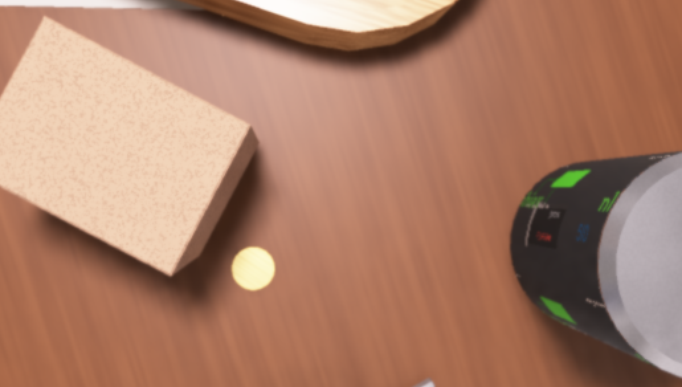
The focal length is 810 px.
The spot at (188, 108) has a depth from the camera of 266 millimetres.
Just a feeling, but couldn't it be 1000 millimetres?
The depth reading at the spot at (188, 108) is 266 millimetres.
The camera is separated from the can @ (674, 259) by 259 millimetres.
